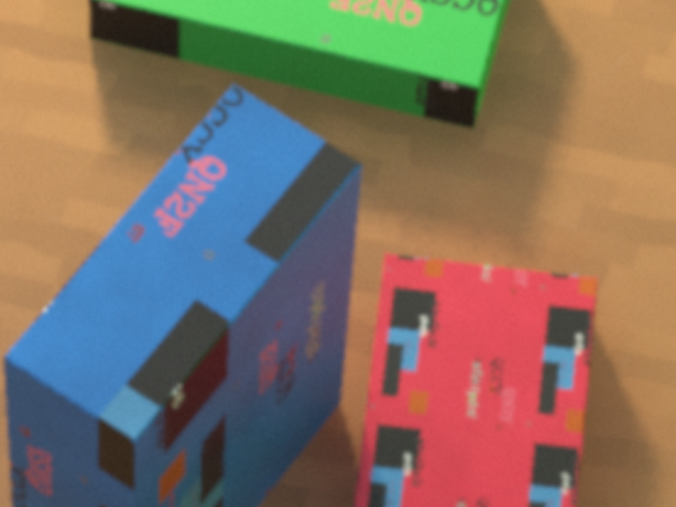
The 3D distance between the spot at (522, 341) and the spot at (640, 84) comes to 0.17 m.
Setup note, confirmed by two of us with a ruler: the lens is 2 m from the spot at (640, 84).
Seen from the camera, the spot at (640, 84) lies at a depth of 2 m.
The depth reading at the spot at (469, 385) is 1.88 m.
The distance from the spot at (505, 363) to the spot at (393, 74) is 0.16 m.
